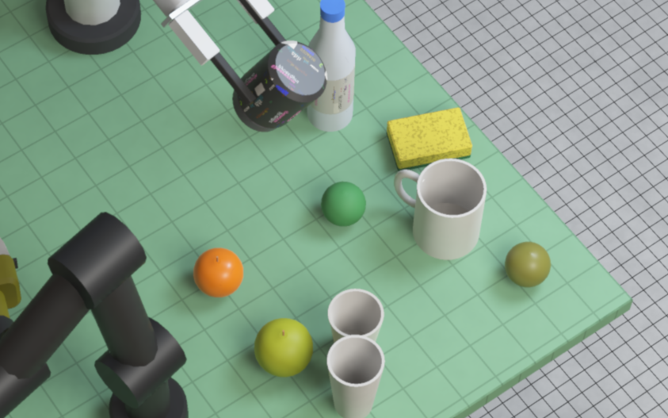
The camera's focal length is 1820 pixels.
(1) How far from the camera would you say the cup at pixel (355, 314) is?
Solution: Around 2.19 m.
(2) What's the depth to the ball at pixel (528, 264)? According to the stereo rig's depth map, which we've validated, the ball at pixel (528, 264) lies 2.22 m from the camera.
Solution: 2.22 m.
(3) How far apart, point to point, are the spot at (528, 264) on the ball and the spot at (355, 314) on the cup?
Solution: Around 0.22 m.
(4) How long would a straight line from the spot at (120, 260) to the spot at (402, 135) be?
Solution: Around 0.58 m.
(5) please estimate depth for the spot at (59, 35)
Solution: Around 2.42 m.
